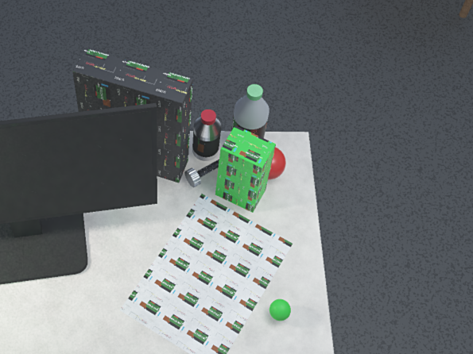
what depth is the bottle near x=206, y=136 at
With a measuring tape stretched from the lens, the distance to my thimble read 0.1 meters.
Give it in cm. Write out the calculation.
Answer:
Real size ≈ 5.5 cm
Endpoints: (193, 134), (220, 136)
Apparent size = √((220 − 193)² + (136 − 134)²) = 27 px
Focal length ≈ 780 px
Depth = focal length × real size ÷ apparent size = 780 × 5.5 ÷ 27 = 158.9 cm
